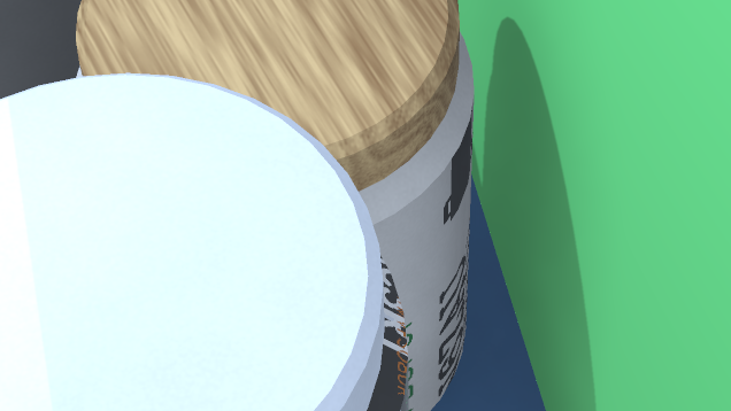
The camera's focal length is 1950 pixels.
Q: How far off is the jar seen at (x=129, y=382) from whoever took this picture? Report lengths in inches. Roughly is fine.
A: 10 in from the camera.
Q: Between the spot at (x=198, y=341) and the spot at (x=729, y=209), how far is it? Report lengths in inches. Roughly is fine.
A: 3 in or so.
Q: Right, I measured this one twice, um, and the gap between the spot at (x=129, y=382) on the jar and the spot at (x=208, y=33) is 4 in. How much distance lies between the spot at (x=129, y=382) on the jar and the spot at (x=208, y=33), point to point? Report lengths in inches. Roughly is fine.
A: 4 in
